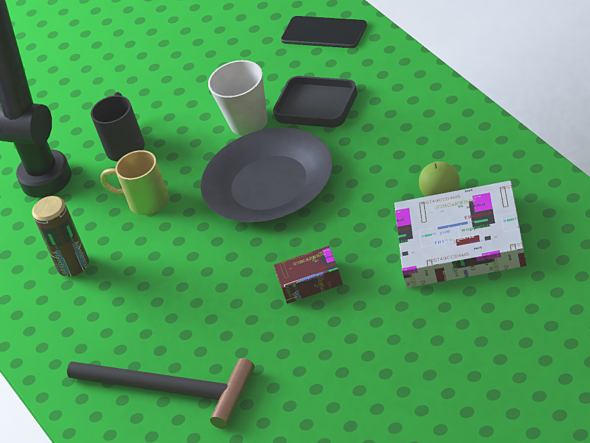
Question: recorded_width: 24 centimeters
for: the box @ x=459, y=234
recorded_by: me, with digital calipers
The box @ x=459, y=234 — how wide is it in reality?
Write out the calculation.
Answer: True span ≈ 24.0 cm (your figure)
Answer: 24.0 cm
